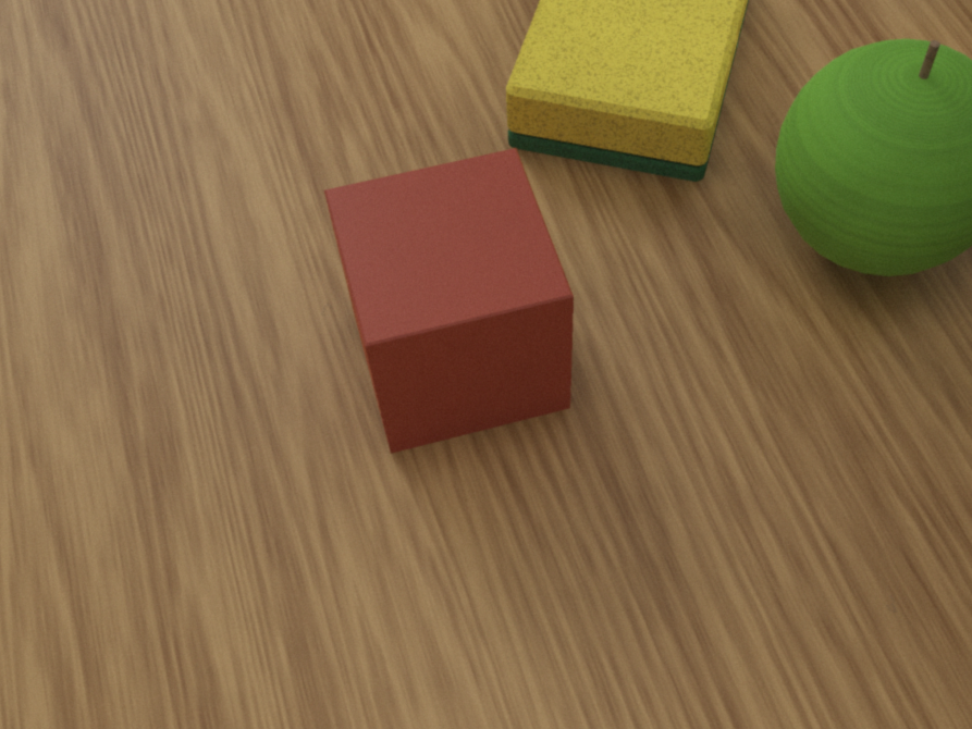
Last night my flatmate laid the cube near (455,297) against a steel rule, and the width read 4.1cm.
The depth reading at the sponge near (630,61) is 28.1cm.
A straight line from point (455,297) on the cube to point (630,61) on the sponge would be 9.9cm long.
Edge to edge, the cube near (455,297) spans 4.1cm.
